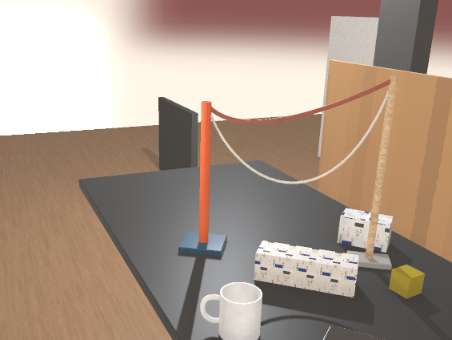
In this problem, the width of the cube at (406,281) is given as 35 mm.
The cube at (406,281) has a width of 35 mm.
